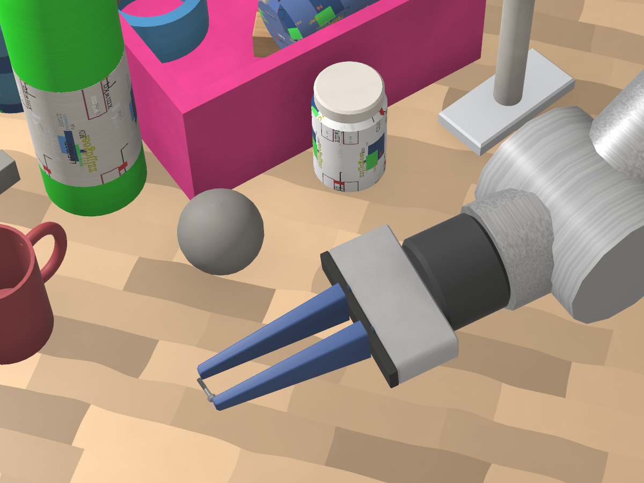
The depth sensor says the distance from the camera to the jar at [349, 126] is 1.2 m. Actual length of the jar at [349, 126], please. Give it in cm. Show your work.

Depth ≈ 120.0 cm (given)
Opposite edges: (349, 61), (349, 191)
Span in pixels = 191 - 61 = 130 px
Focal length ≈ 1480 px
Physical span = depth · span in pixels / focal length = 120.0 · 130 / 1480 = 10.5 cm
